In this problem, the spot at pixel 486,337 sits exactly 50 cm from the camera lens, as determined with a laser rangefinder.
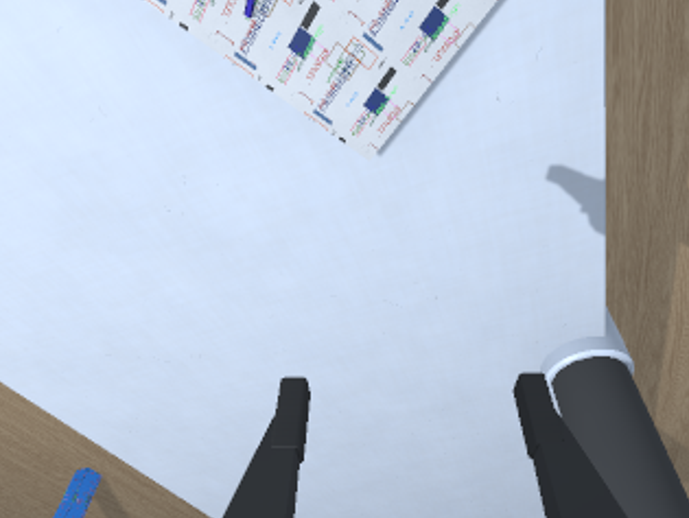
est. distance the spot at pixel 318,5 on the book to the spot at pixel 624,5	92 cm
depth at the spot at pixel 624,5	95 cm
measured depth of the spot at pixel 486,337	50 cm
